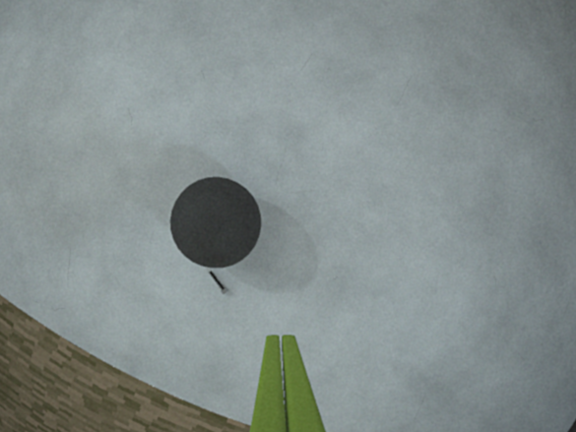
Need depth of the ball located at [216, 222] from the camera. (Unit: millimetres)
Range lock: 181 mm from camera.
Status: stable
181
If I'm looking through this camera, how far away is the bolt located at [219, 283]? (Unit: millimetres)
237
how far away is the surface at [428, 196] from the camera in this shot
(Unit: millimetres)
246
